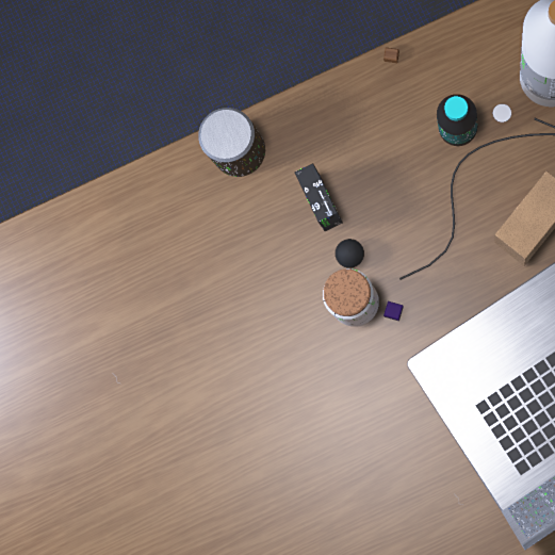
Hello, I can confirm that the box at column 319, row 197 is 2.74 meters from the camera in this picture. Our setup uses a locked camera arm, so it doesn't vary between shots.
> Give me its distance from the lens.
2.74 meters
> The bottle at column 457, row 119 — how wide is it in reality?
around 0.07 meters
